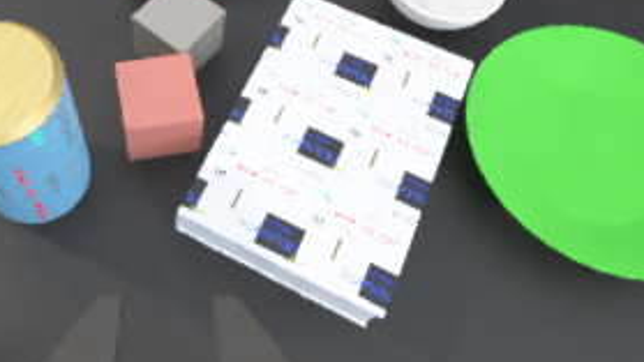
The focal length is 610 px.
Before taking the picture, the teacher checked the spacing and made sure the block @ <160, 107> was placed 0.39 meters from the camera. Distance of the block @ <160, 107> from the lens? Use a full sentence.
The camera depth at the block @ <160, 107> is 0.39 meters.
